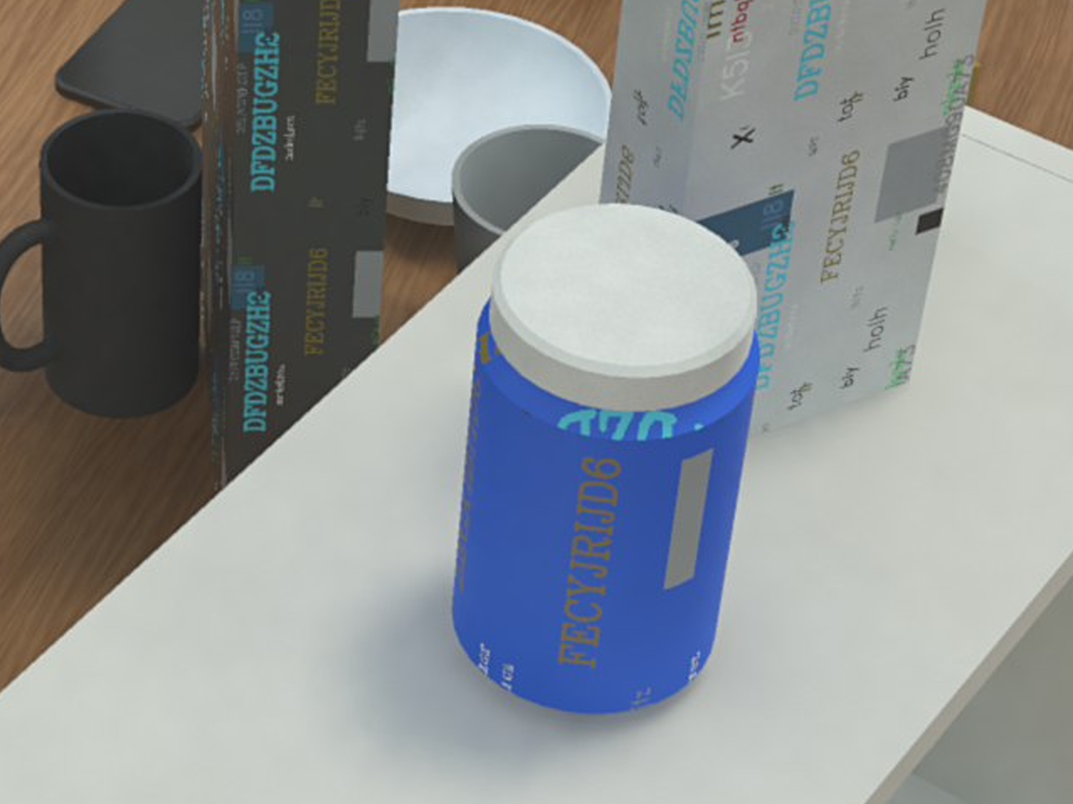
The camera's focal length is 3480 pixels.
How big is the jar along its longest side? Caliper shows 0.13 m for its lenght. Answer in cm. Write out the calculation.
Physical size: about 13.0 cm (as stated)
No estimate is needed, so the answer is 13.0 cm.
